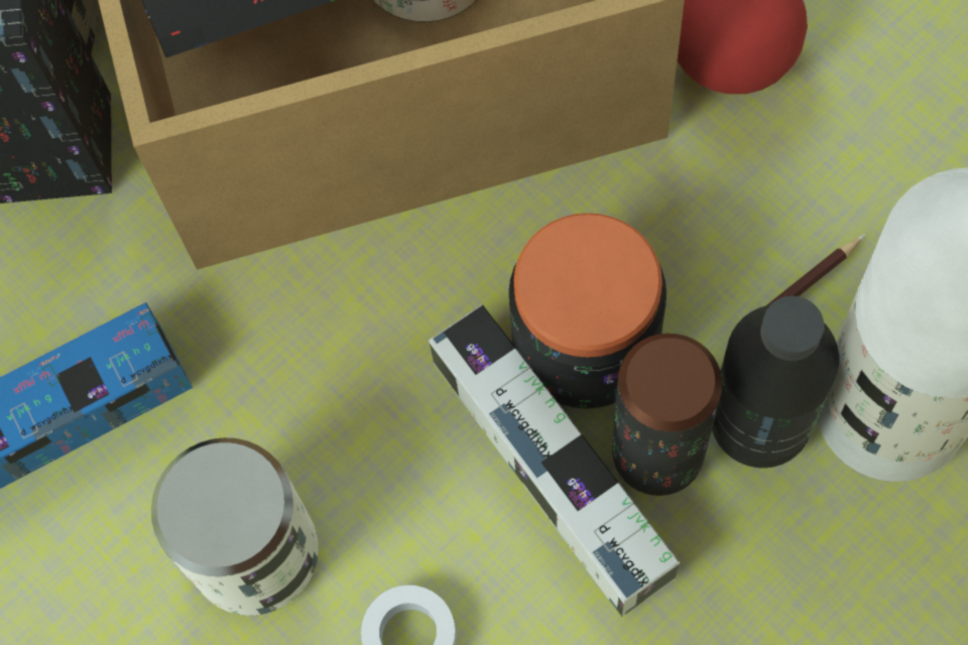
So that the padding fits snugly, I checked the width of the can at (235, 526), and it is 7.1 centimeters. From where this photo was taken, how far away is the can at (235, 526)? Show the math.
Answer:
True span = 7.1 cm (as stated)
Opposite edges: (184, 574), (288, 478)
Span in the image = √((288 - 184)² + (574 - 478)²) = 142 px
Focal length ≈ 1790 px
Distance = focal length × true span / span in the image = 1790 × 7.1 / 142 = 89.5 cm
